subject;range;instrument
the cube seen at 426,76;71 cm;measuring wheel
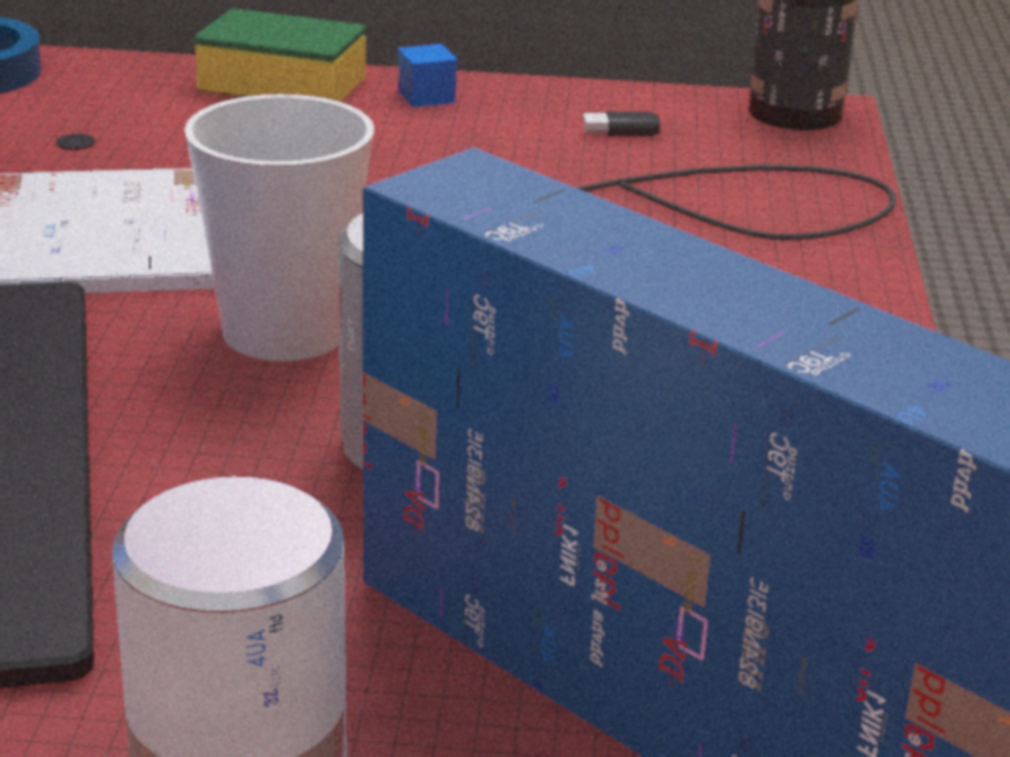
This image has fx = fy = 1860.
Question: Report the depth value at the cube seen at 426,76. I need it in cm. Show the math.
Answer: Distance from the camera = 71.0 cm (as stated)
No estimate is needed, so the answer is 71.0 cm.
